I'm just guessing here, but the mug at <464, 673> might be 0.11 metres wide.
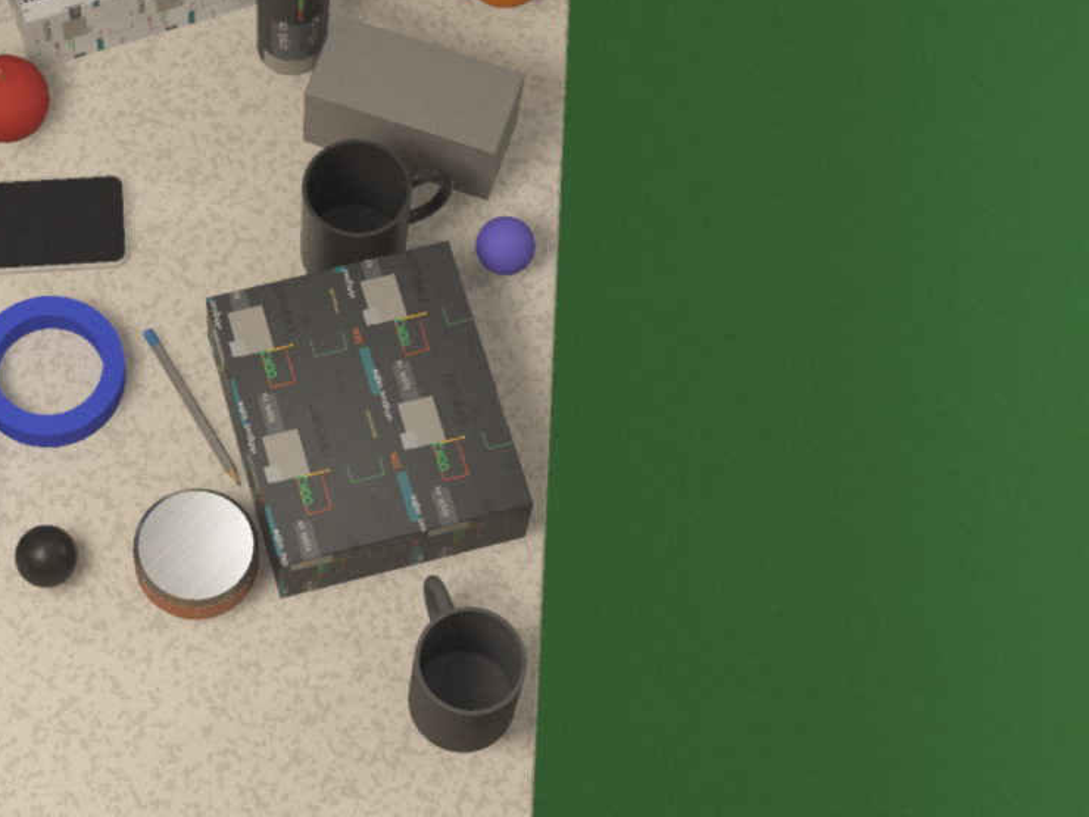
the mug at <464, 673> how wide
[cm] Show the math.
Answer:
Distance from the camera ~ 181.4 cm
Opposite edges: (414, 659), (524, 674)
Apparent span = sqrt((524 - 414)**2 + (674 - 659)**2) = 111 px
Focal length ~ 2730 px
True span = distance from the camera * apparent span / focal length = 181.4 * 111 / 2730 = 7.4 cm
